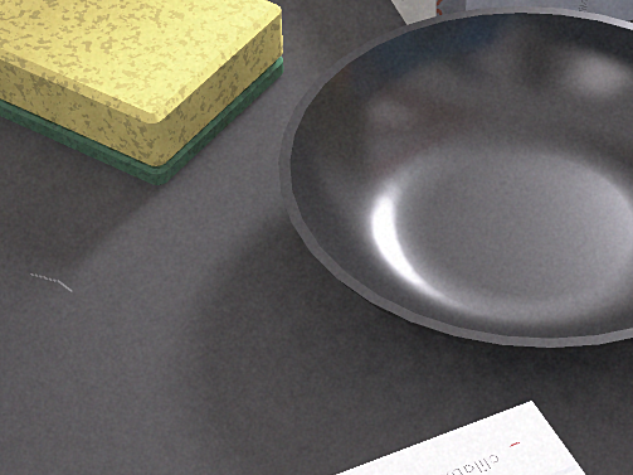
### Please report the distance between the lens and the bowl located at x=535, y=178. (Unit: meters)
About 0.573m

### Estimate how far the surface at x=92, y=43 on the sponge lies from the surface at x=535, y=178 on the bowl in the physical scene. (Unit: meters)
About 0.129m

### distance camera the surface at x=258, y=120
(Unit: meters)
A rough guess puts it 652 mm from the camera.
About 0.6m

